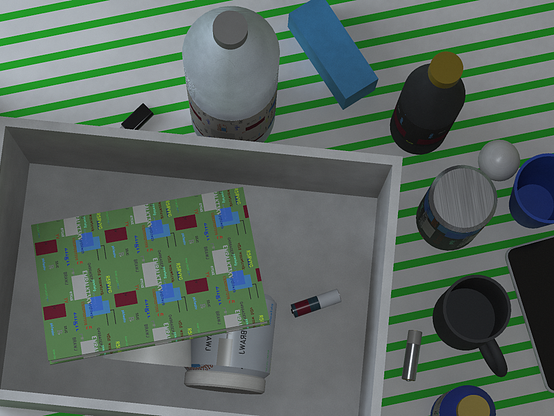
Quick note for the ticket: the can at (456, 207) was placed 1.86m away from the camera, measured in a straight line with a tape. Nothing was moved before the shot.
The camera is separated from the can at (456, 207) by 1.86m.
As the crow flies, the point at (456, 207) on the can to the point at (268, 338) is 0.28m.
